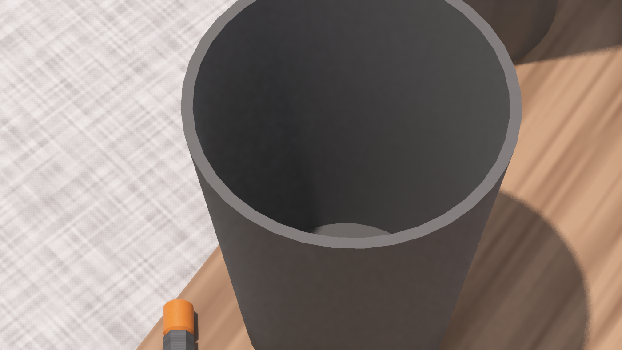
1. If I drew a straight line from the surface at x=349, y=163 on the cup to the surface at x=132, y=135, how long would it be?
approx. 8.1 cm
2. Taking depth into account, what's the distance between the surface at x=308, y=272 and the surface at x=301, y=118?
approx. 7.9 cm
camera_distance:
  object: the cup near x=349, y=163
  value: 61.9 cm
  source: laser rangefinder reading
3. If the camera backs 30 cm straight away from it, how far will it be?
91.9 cm
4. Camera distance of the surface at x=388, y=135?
approx. 60.6 cm
